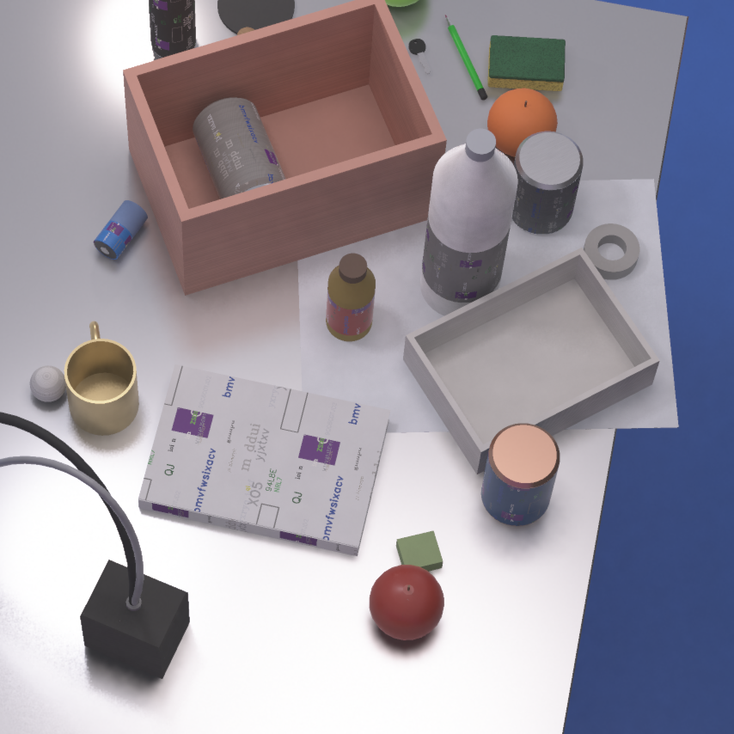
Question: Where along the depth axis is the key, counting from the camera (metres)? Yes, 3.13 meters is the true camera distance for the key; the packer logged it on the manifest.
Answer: 3.13 meters.

